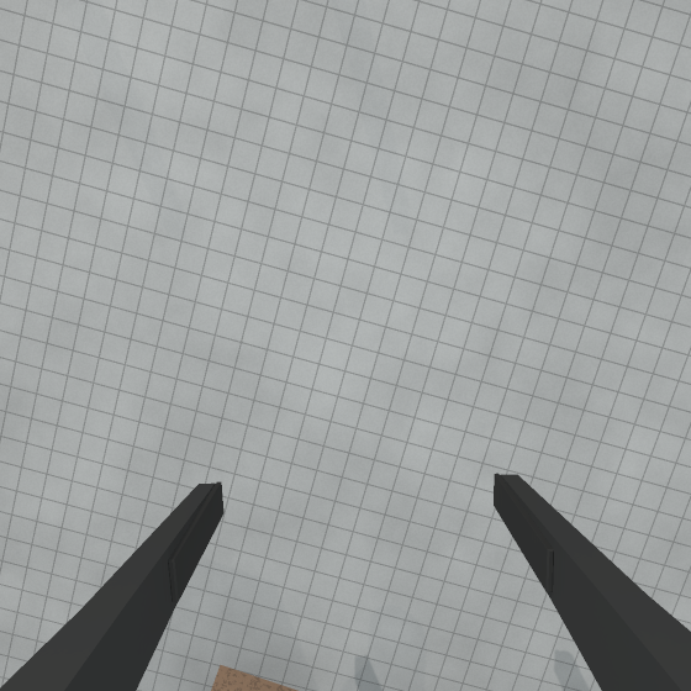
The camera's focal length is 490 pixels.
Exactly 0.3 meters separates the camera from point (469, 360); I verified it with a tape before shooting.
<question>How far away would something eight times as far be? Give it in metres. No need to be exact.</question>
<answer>2.4</answer>
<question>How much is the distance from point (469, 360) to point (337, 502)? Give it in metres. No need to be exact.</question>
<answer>0.12</answer>
